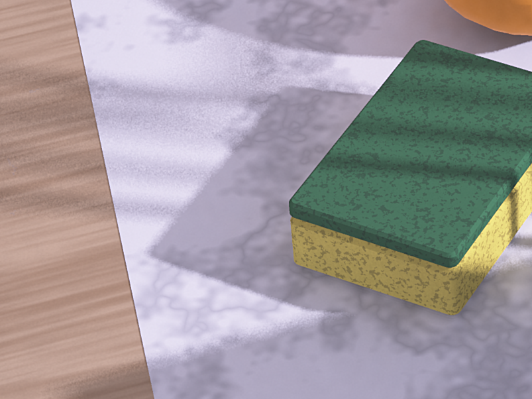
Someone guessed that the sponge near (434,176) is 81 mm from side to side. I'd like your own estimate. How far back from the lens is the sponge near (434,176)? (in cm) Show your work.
Actual span ≈ 6.1 cm
Edges: (356, 117), (516, 232)
Span in the image = √((516 − 356)² + (232 − 117)²) = 197 px
Focal length ≈ 3090 px
Distance = focal length × actual span ÷ span in the image = 3090 × 6.1 ÷ 197 = 95.7 cm
